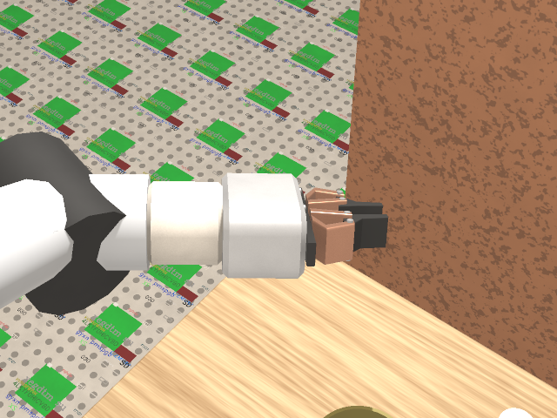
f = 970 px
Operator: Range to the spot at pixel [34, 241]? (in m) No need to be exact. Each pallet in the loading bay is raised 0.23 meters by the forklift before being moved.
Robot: 0.59 meters.
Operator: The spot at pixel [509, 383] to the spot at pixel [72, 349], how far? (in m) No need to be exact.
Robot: 1.32 meters.
